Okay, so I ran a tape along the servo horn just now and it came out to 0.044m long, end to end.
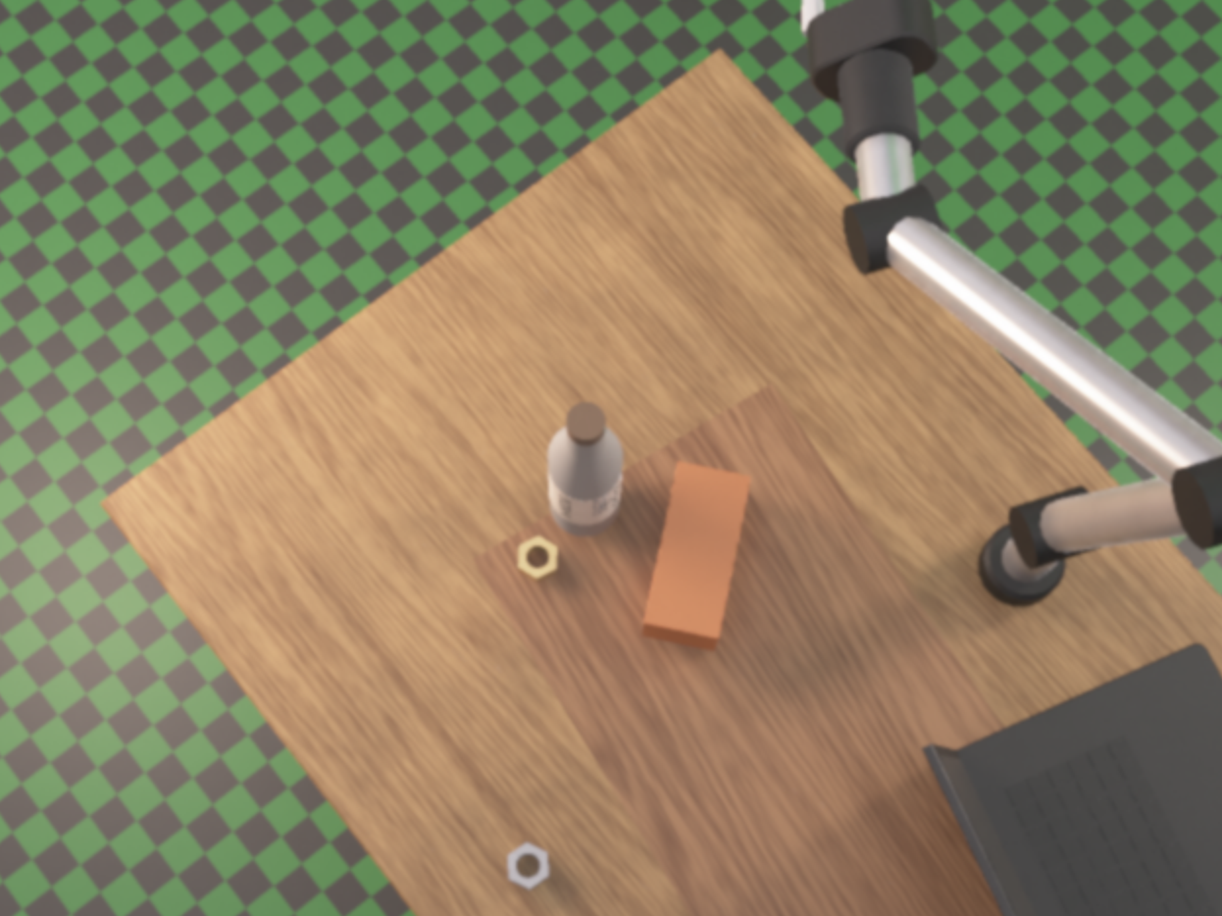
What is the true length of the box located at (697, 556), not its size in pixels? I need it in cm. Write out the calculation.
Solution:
Distance from the camera ≈ 158.8 cm
Endpoints: (679, 642), (713, 469)
Size in pixels = sqrt((713 - 679)^2 + (642 - 469)^2) = 176 px
Focal length ≈ 1910 px
Physical size = distance from the camera * size in pixels / focal length = 158.8 * 176 / 1910 = 14.6 cm
